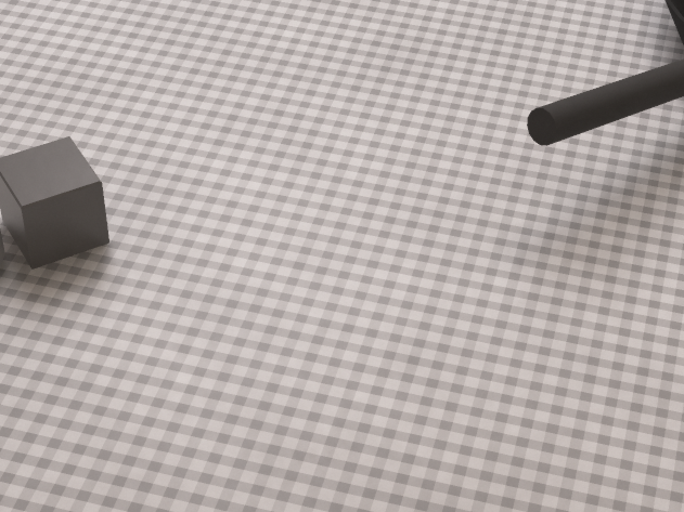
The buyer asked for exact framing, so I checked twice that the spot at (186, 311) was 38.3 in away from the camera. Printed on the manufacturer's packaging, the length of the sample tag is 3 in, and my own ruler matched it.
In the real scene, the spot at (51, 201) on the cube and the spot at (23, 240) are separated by 1.6 in, point to point.
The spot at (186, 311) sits 38.3 in from the camera.
